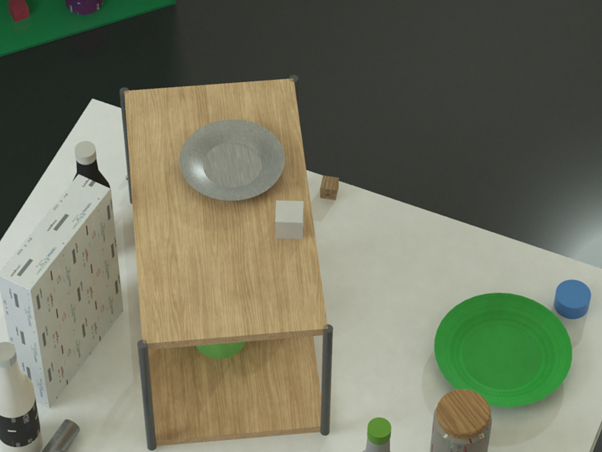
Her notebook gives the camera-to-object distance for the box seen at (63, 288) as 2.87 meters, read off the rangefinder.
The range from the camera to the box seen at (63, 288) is 2.87 meters.
